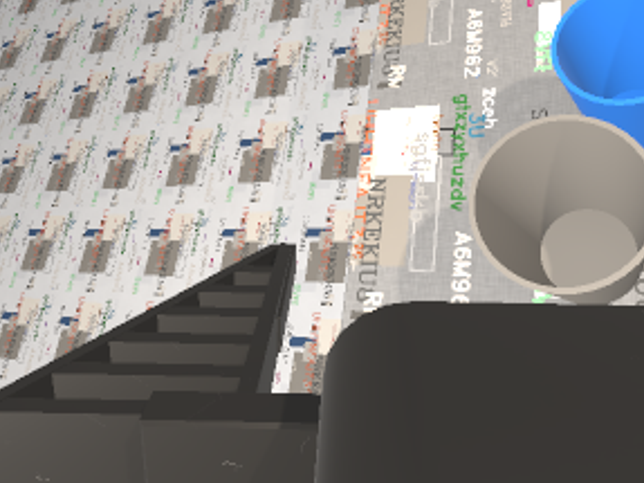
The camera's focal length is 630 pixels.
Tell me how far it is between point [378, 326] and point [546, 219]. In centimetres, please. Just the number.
35
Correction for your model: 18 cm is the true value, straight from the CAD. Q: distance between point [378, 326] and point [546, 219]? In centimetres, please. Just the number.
18
